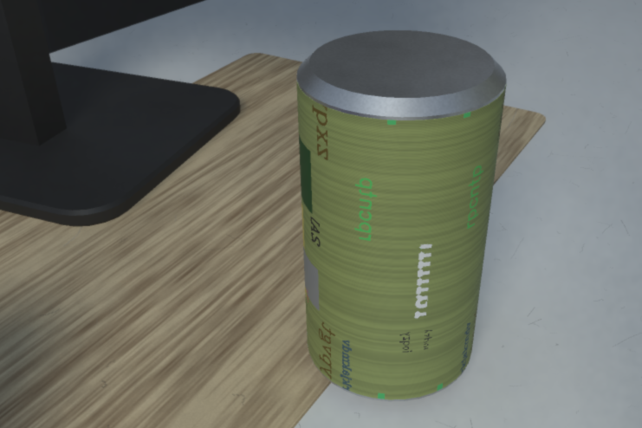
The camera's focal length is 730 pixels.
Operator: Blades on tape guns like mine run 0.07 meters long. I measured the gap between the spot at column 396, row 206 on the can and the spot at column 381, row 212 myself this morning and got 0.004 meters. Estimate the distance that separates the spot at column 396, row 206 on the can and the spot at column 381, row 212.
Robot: 0.004 meters.
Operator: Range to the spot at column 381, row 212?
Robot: About 0.174 meters.
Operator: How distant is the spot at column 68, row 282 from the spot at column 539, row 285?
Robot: About 0.169 meters.
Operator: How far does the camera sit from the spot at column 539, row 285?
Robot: About 0.258 meters.
